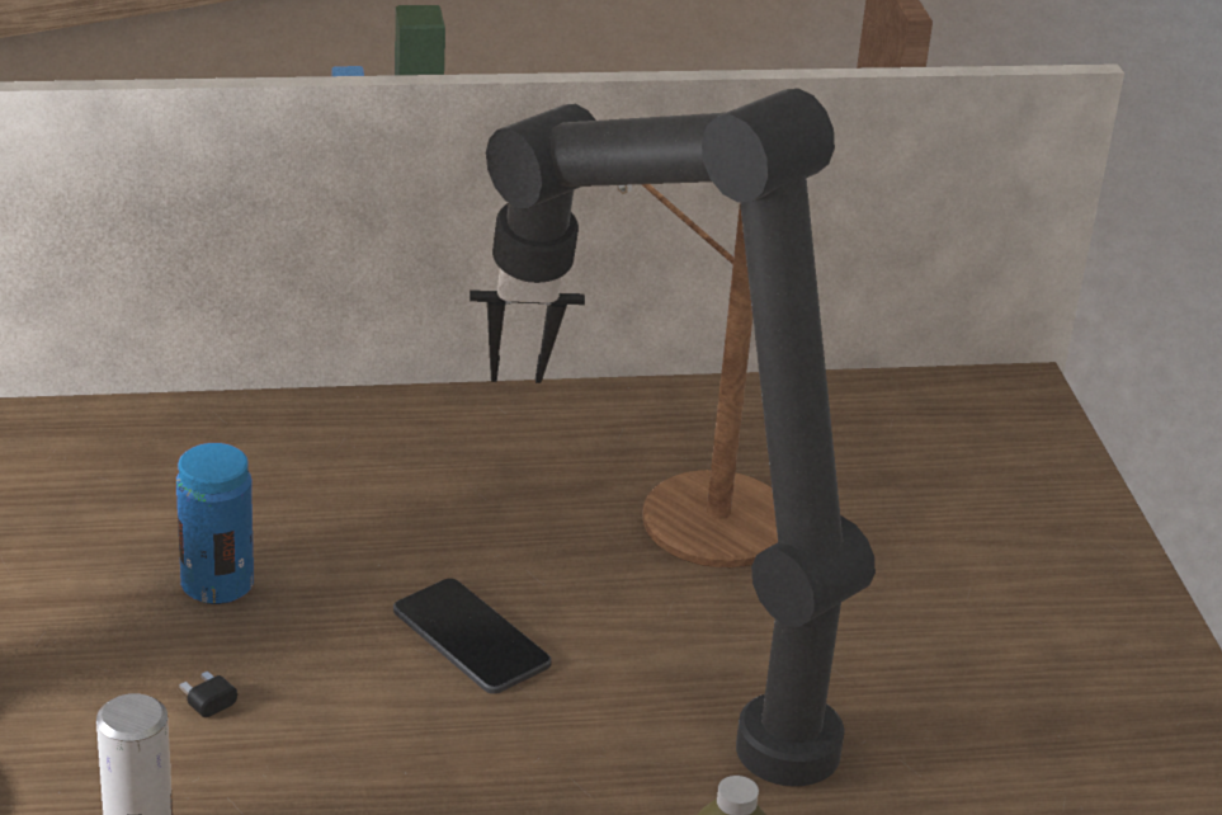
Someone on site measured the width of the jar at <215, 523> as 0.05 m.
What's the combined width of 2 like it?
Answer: 0.1 m.
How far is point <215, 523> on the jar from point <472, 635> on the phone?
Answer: 0.19 m.
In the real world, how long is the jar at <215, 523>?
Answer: 0.11 m.
